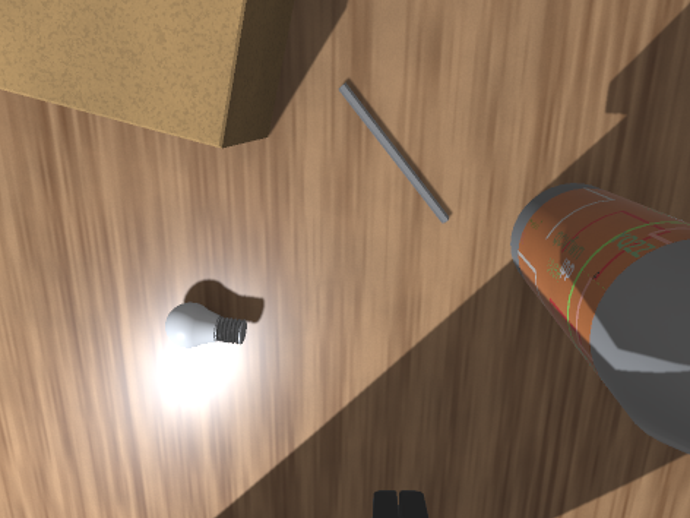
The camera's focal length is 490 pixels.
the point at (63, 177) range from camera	9.1 inches
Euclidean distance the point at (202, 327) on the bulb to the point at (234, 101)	4.3 inches
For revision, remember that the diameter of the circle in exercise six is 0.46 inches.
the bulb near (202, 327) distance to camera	9 inches
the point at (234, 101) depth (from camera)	6.3 inches
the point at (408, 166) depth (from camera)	8.4 inches
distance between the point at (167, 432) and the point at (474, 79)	9.1 inches
